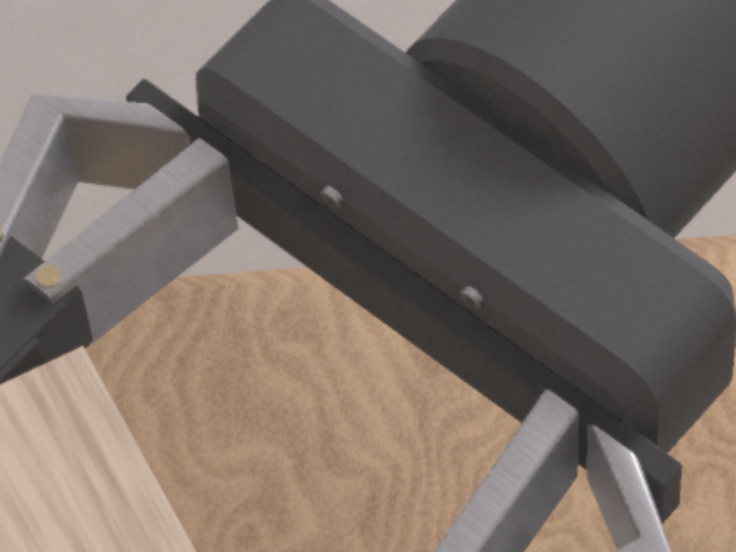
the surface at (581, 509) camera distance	1.408 m
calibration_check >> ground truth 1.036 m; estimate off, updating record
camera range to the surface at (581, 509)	1.036 m
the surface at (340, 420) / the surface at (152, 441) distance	0.056 m
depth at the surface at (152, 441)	0.968 m
